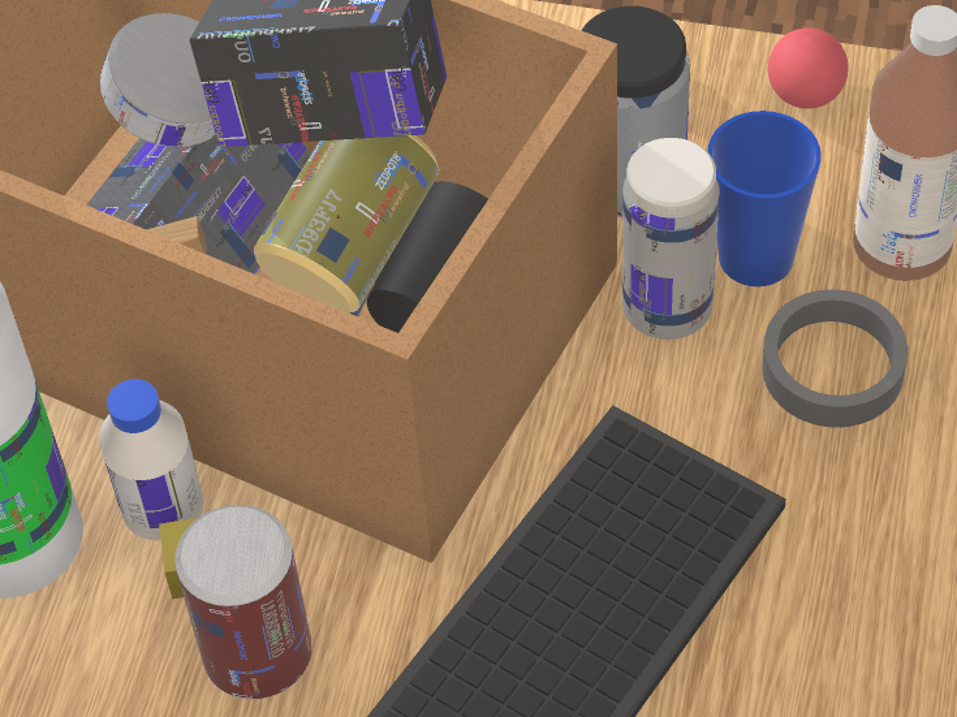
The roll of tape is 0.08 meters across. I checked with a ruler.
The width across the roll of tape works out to 0.08 meters.
